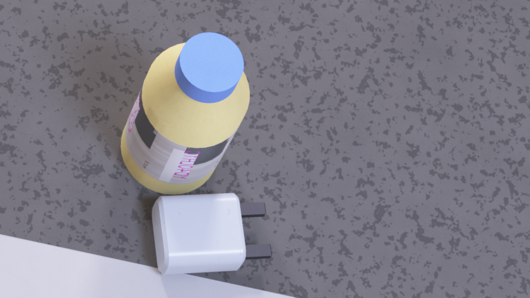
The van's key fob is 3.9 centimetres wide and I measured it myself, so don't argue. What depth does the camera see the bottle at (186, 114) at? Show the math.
Actual span ≈ 4.9 cm
Edge pixels: (140, 89), (233, 135)
Span in pixels = √((233 - 140)² + (135 - 89)²) = 104 px
Focal length ≈ 2010 px
Distance from the camera = focal length · actual span / span in pixels = 2010 · 4.9 / 104 = 94.7 cm
